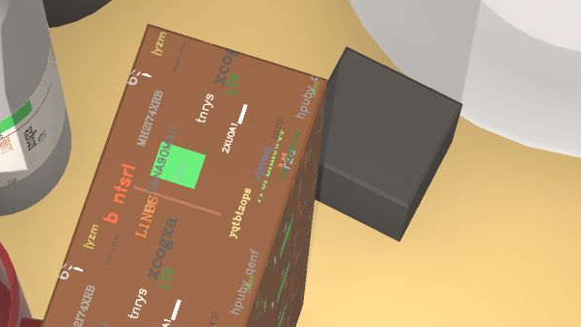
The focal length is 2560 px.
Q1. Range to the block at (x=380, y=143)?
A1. 92.9 cm

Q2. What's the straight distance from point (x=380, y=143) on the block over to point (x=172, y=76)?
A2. 24.2 cm

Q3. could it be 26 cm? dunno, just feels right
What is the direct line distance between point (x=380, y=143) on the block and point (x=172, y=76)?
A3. 24.2 cm

